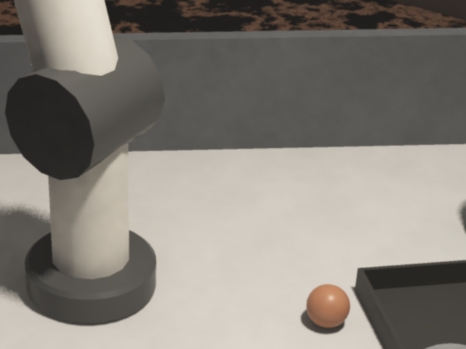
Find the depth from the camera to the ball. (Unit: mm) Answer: 922 millimetres
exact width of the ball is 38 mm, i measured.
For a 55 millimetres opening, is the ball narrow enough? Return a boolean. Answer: true
